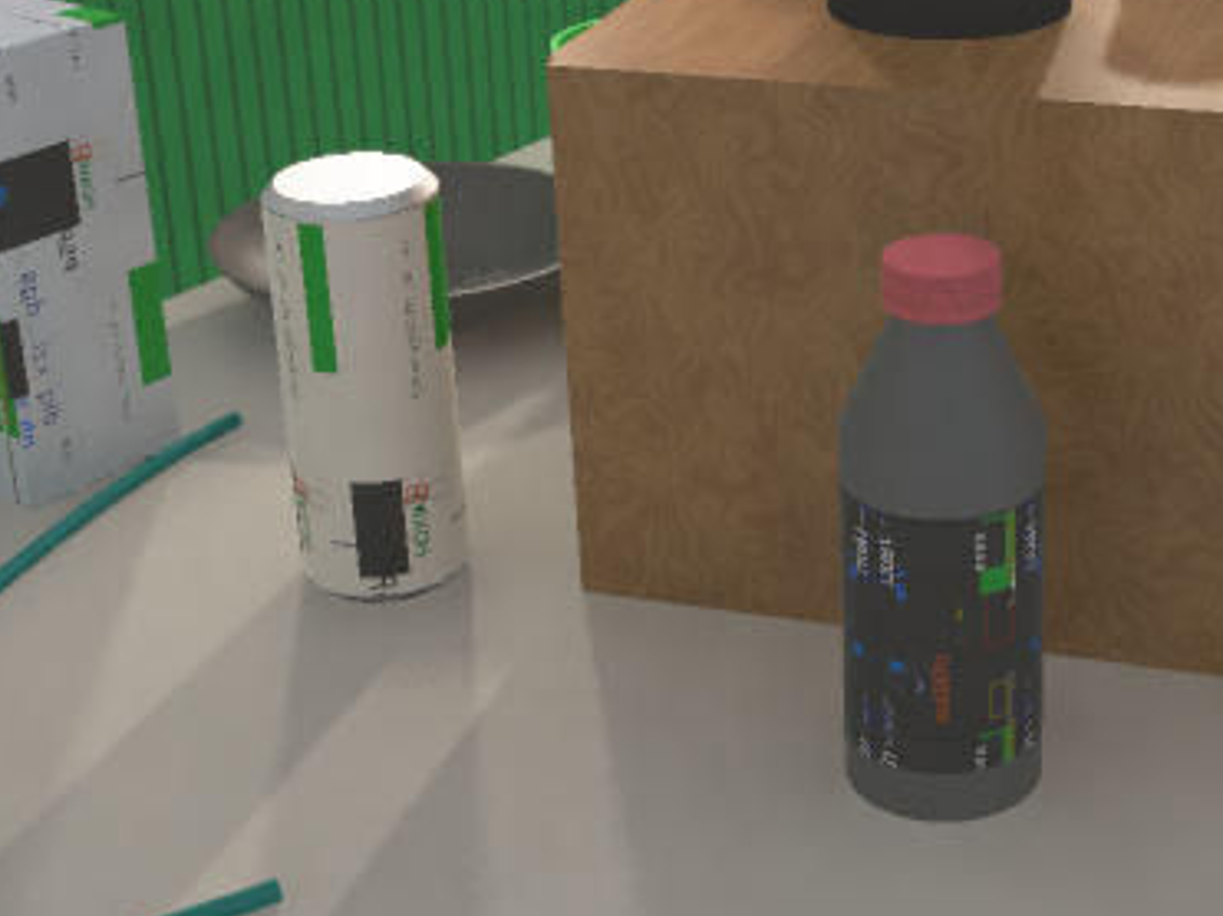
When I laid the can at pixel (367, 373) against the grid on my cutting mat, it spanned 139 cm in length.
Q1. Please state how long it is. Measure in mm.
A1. Roughly 139 mm. The 139 cm figure must have the wrong number or unit.

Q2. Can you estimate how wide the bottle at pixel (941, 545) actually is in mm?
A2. 52 mm

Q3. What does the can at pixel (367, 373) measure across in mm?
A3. 51 mm

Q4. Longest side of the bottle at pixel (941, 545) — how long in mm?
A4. 158 mm

